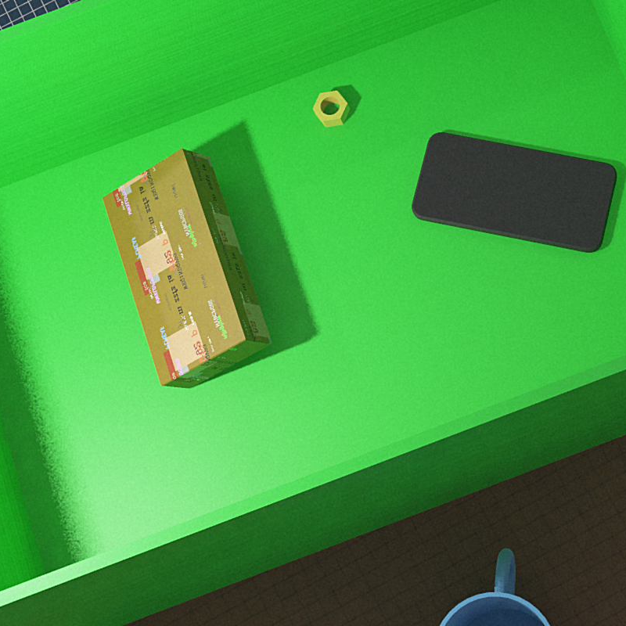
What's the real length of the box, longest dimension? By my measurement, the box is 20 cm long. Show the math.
Actual size = 20.0 cm (your figure)
Answer: 20.0 cm
